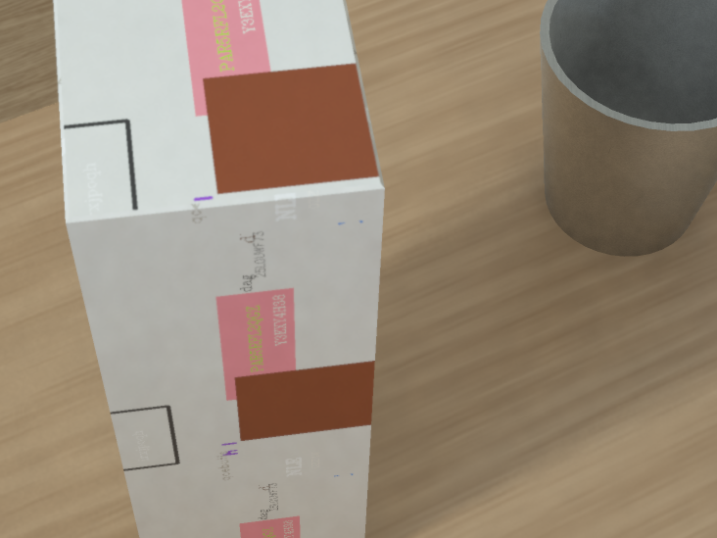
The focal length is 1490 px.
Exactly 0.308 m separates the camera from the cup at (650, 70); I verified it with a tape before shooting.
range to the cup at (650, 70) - 0.308 m.
